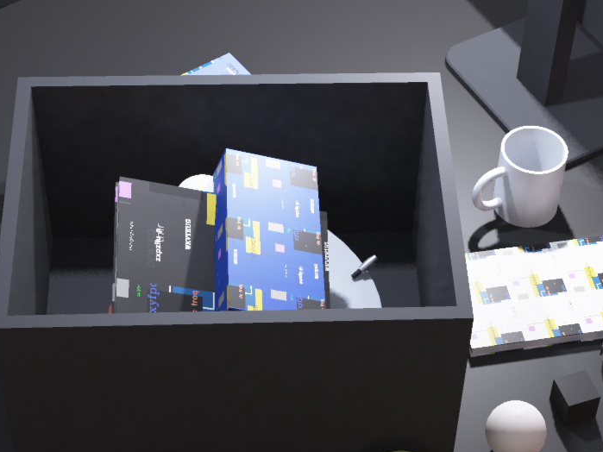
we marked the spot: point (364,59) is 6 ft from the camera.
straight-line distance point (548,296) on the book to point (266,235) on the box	1.1 ft
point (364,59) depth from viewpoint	6 ft
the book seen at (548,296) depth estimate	5.2 ft
